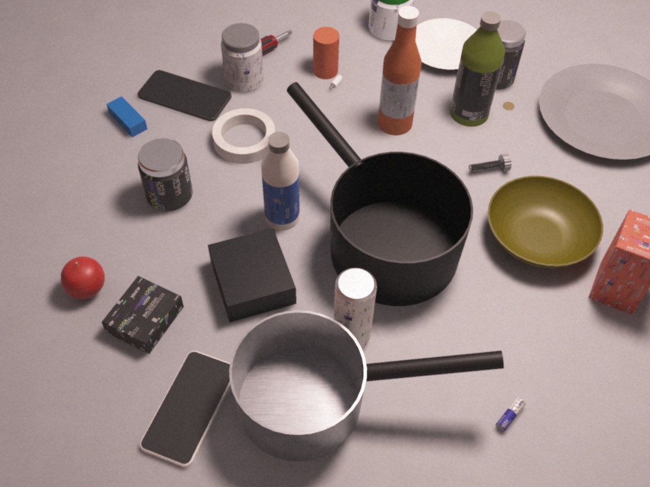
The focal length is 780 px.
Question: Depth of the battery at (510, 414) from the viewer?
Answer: It's 1.026 m away.

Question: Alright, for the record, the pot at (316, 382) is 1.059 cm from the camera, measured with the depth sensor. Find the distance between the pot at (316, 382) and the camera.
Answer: I think there's been a mix-up: it looks like 1.059 m, not 1.059 cm.

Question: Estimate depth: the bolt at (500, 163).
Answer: Somewhere near 1.277 m.

